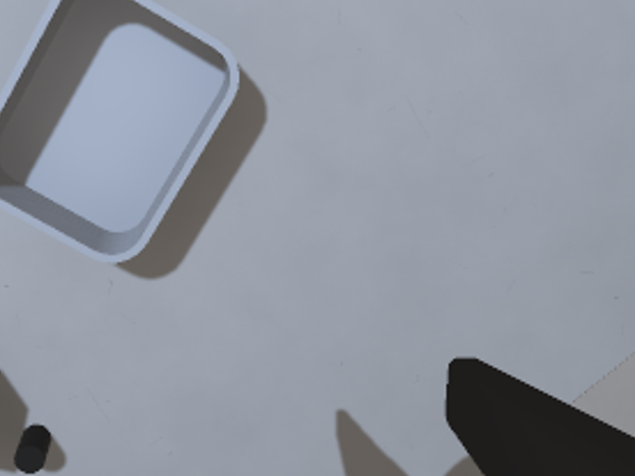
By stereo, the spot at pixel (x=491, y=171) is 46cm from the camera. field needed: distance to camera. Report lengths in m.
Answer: 0.46
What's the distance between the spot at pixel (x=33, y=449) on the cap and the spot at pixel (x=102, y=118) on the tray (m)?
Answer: 0.213
